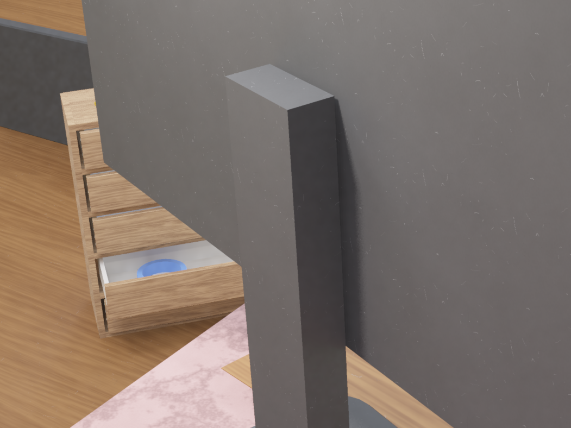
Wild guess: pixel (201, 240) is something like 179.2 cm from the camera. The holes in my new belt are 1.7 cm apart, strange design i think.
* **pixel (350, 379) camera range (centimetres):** 85.7
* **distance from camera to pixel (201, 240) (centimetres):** 243.5
